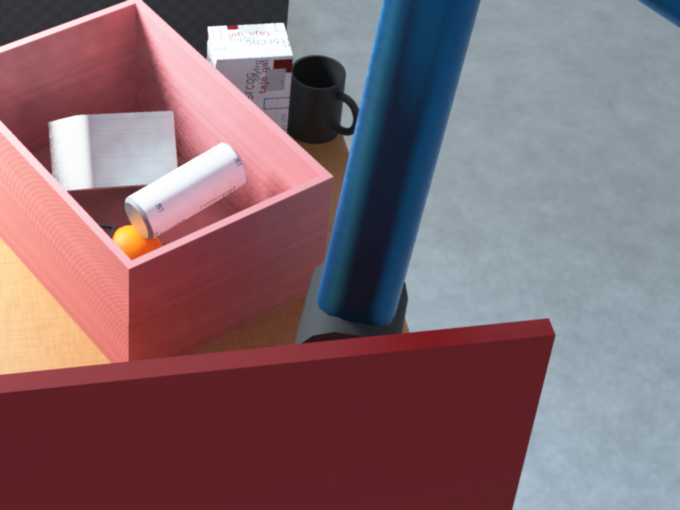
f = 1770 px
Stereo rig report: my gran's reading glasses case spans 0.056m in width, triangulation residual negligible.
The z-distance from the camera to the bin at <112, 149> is 1.96m.
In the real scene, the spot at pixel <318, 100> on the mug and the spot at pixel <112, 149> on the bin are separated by 0.3m, point to point.
